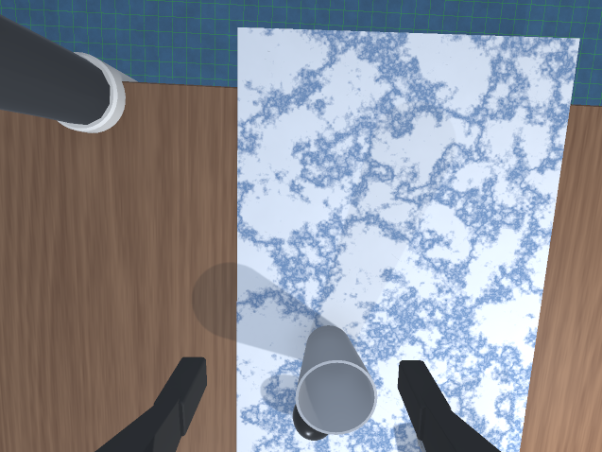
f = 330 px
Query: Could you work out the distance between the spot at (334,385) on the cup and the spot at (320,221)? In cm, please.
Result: Around 21.1 centimeters.
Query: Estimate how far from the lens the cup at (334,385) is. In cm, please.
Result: Roughly 42.9 centimeters from the viewpoint.
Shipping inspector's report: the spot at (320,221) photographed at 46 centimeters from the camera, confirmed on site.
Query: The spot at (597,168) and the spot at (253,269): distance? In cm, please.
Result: It comes to 48.5 centimeters.
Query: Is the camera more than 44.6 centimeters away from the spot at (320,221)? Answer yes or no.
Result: Yes
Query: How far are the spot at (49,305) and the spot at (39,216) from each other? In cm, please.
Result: It comes to 13 centimeters.
